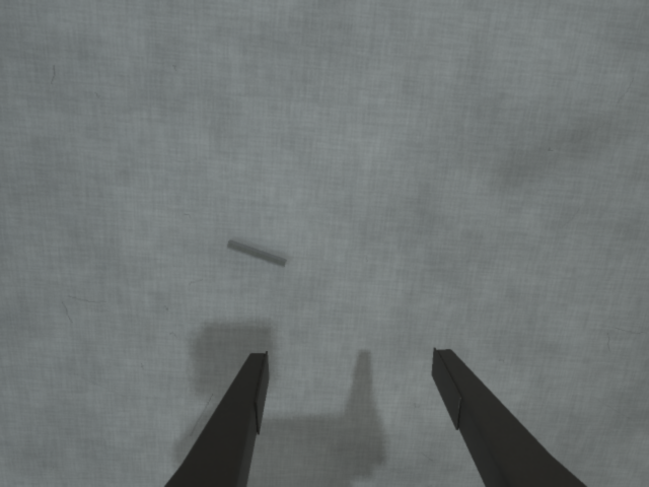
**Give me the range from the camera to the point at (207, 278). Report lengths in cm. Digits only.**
22

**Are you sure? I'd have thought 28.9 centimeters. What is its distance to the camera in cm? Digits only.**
22

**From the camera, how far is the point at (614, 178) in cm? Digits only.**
21.5

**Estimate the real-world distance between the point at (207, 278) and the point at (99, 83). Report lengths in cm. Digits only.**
10.8

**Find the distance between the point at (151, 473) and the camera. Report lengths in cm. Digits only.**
25.2

